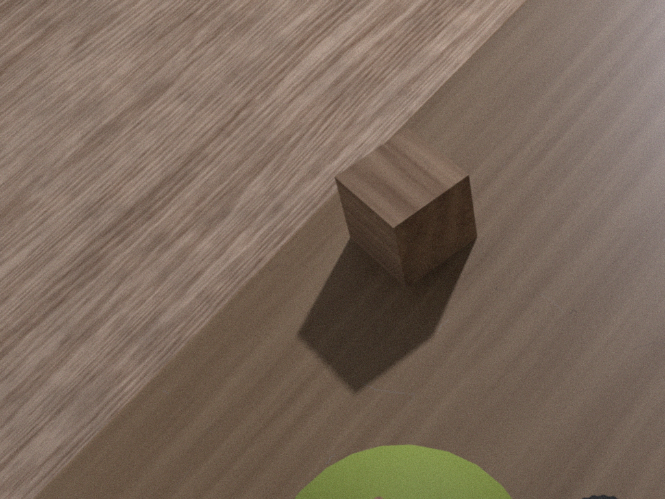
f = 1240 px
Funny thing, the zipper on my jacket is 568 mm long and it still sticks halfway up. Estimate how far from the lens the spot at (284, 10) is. Approx. 1741 mm.
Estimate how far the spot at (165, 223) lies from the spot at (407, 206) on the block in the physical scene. Approx. 1189 mm.
